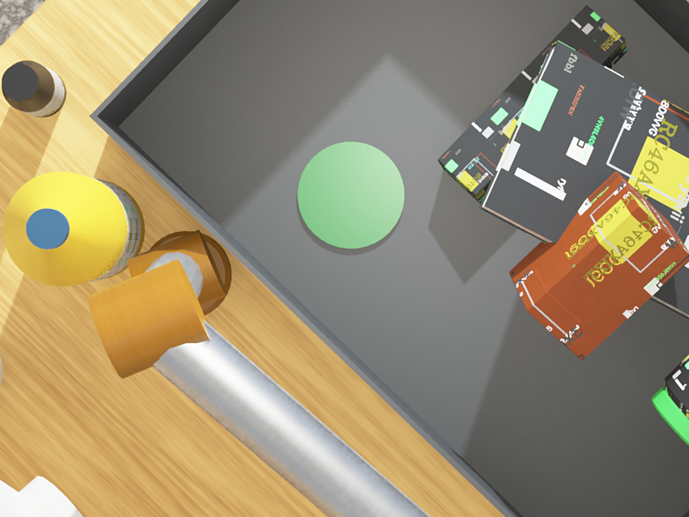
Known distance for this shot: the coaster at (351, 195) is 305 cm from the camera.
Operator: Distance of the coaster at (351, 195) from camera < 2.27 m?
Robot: no
